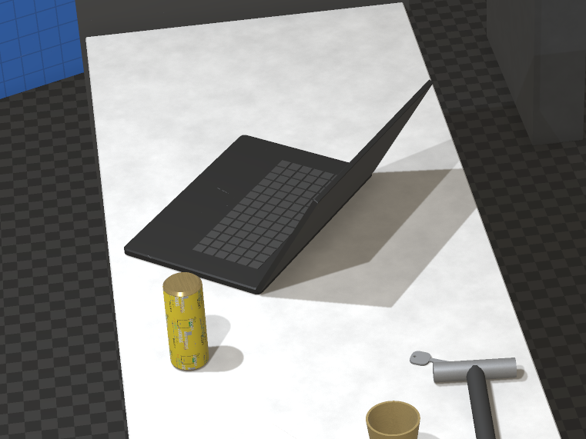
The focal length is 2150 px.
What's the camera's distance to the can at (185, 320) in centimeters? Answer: 287
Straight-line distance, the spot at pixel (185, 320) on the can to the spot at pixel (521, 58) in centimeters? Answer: 231
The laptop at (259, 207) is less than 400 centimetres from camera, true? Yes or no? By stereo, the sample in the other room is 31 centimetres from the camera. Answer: Yes.
